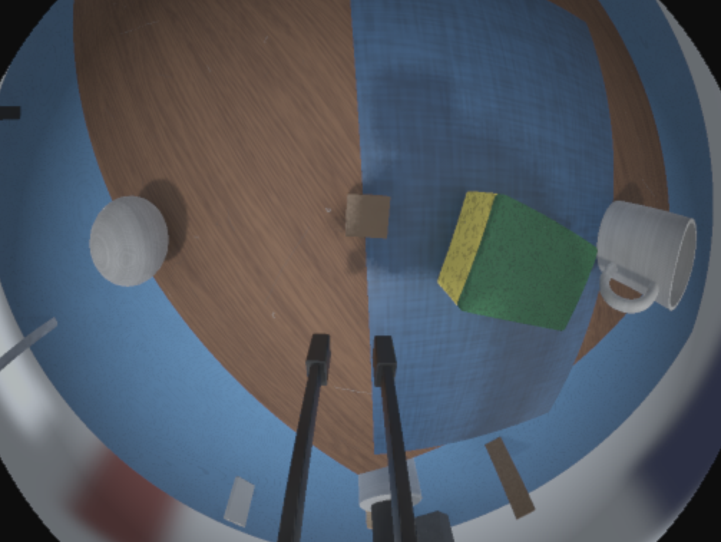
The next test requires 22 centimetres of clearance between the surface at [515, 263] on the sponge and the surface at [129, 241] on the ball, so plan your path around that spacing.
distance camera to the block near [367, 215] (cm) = 12
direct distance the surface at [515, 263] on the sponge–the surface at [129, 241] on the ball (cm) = 20
